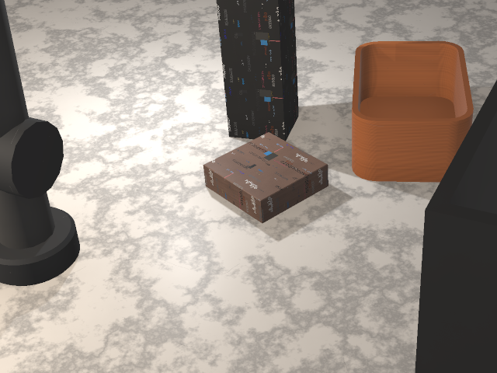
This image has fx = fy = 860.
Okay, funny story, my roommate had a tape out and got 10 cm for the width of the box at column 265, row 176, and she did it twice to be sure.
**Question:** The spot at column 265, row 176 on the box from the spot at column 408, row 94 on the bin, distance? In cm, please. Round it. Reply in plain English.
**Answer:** Straight-line distance, the spot at column 265, row 176 on the box to the spot at column 408, row 94 on the bin: 26 cm.

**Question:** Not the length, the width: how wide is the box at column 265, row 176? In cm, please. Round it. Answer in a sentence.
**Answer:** The width across the box at column 265, row 176 works out to 10 cm.

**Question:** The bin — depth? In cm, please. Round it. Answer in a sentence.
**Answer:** The camera sees the bin at a depth of 103 cm.

